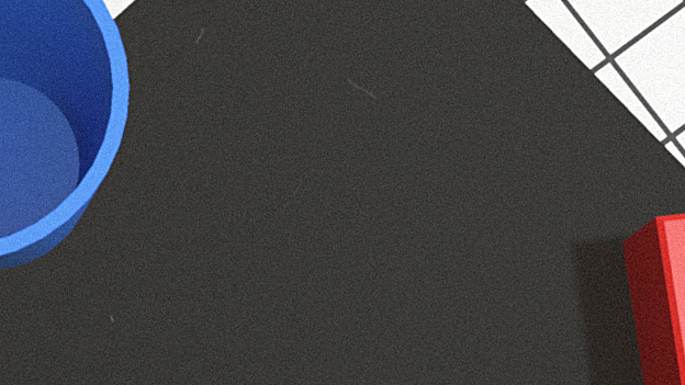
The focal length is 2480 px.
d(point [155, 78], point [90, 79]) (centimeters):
12.6
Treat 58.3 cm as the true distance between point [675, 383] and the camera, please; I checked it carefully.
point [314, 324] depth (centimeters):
61.9
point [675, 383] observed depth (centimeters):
58.3
